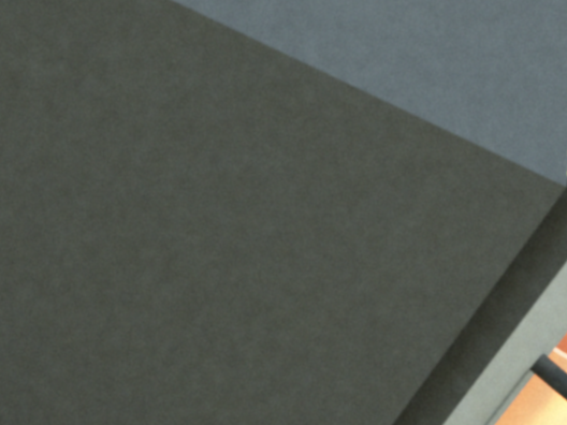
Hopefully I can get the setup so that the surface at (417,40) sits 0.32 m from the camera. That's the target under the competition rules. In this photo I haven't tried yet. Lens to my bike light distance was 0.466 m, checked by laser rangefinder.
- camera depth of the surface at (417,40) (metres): 0.673
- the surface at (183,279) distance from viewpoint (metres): 0.703
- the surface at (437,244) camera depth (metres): 0.676
